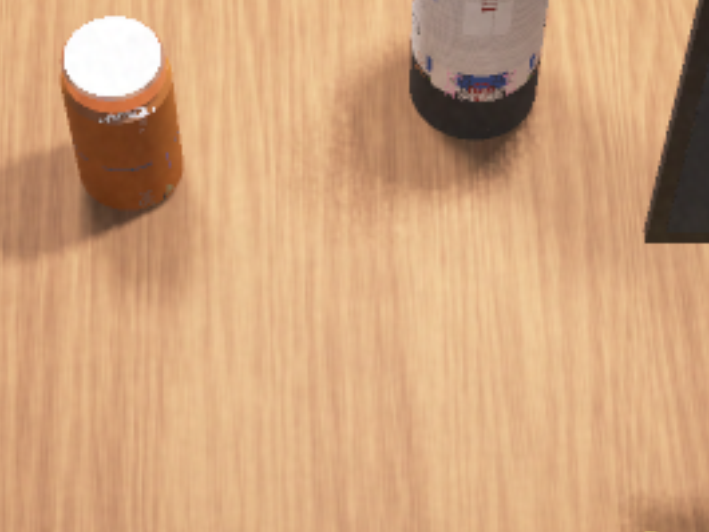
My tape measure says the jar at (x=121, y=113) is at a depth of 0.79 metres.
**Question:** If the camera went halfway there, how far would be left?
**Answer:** 0.395 metres

